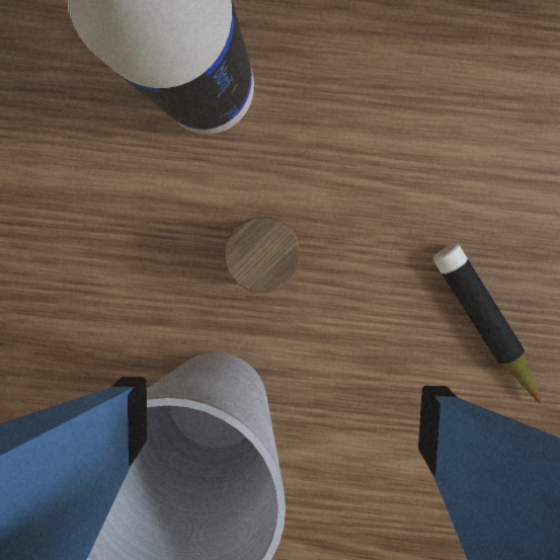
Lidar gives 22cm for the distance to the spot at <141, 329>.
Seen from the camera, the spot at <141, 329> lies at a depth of 22cm.
